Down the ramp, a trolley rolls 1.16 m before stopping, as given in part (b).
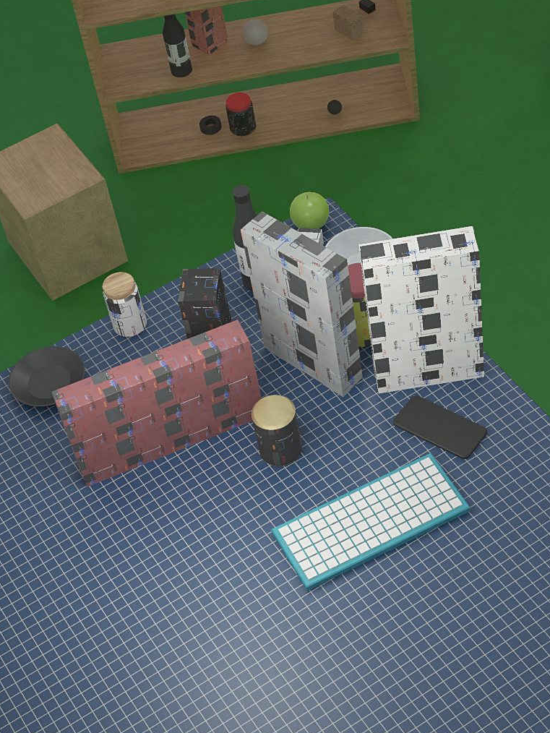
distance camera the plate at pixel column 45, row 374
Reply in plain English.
Close to 2.92 m.
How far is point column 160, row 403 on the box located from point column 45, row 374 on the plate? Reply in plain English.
Close to 0.34 m.
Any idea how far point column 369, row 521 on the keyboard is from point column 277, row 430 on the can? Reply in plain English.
Somewhere around 0.21 m.
